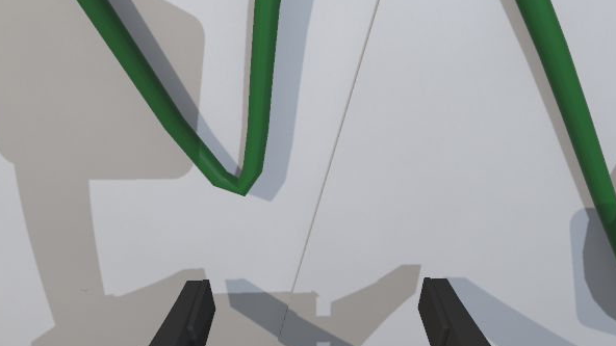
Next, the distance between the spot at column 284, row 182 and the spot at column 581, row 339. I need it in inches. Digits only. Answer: 5.1
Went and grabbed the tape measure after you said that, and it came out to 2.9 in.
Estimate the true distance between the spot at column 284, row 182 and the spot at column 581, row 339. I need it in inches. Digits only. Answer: 2.9
